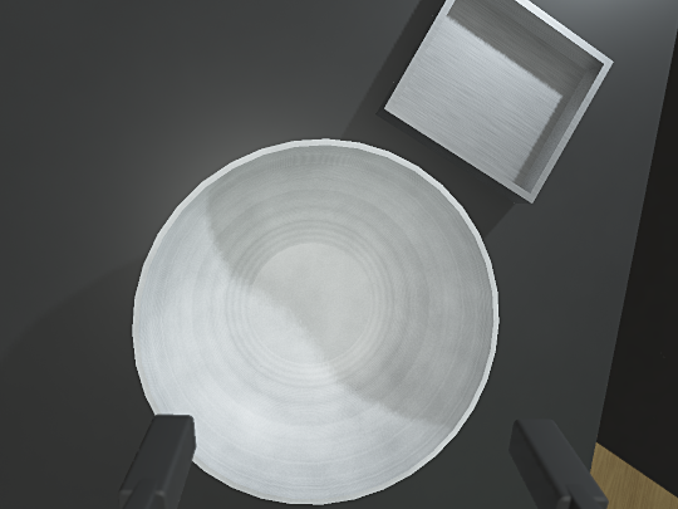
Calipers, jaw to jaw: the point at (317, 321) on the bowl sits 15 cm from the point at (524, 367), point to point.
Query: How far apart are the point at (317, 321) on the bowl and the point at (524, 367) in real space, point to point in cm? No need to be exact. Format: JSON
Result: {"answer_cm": 15}
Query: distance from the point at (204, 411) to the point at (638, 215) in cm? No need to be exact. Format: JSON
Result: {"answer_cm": 32}
